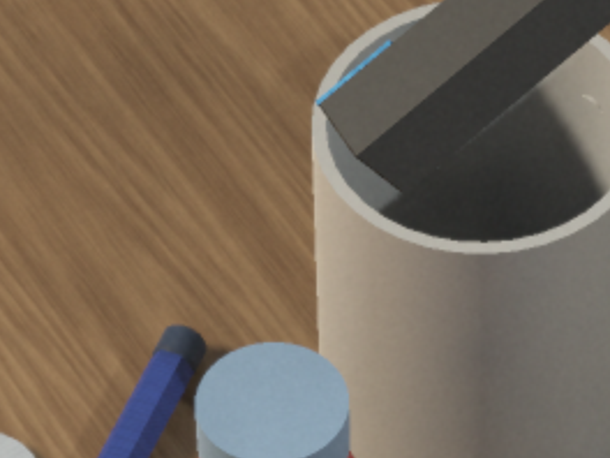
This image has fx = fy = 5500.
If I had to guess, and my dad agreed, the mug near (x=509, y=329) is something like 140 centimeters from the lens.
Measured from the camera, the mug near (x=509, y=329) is 114.8 centimeters away.
